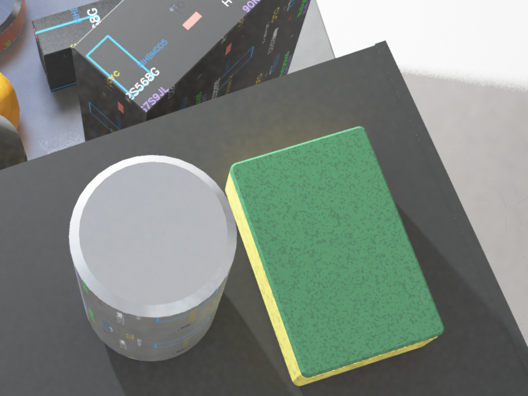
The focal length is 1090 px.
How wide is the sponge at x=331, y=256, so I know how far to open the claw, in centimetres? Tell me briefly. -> It measures about 7.4 centimeters.
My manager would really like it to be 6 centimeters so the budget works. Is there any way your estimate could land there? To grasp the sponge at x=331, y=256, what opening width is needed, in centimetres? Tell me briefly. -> Roughly 7.4 centimeters.
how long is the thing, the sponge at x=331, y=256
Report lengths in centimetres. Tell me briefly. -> Roughly 10.9 centimeters.
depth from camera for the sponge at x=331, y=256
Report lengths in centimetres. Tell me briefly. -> About 51.3 centimeters from the camera.
